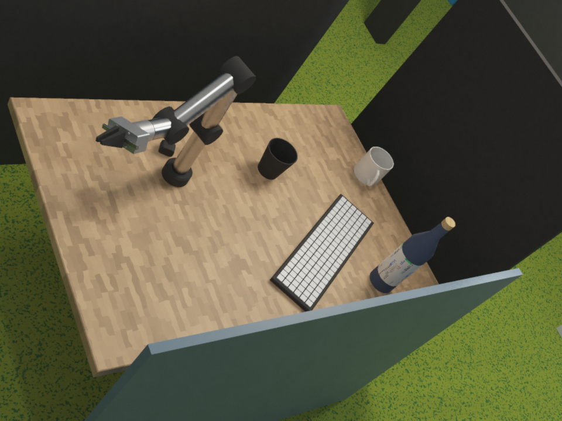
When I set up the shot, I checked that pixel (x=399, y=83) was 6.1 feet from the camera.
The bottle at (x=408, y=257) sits 4.8 feet from the camera.
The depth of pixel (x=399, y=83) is 6.1 feet.
